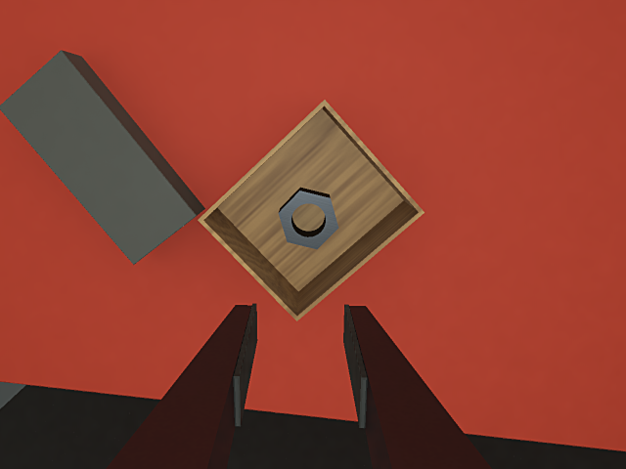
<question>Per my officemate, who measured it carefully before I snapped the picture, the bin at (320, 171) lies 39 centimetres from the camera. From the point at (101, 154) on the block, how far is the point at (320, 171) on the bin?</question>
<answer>roughly 16.8 centimetres</answer>
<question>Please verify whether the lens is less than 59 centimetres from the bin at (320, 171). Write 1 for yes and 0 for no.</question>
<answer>1</answer>
